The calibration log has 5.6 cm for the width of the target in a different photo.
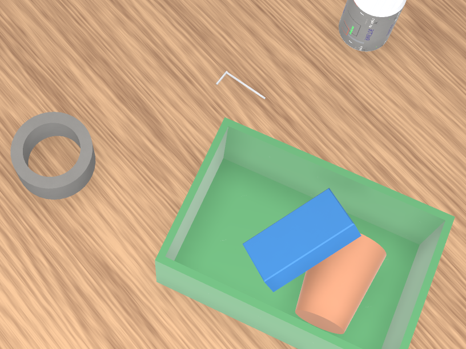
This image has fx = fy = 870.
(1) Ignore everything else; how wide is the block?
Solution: ~6.7 cm.
